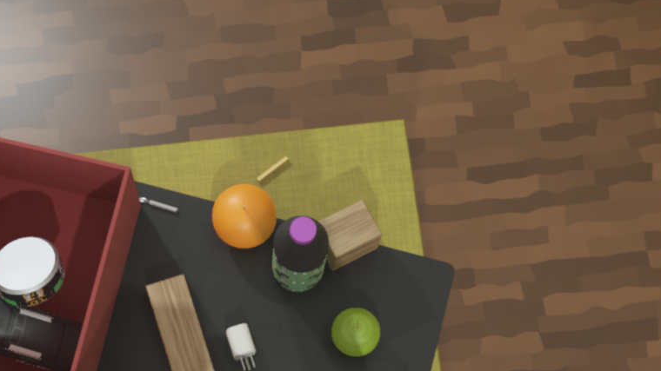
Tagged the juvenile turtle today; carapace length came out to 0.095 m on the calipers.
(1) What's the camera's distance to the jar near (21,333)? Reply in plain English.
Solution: 1.72 m, roughly.
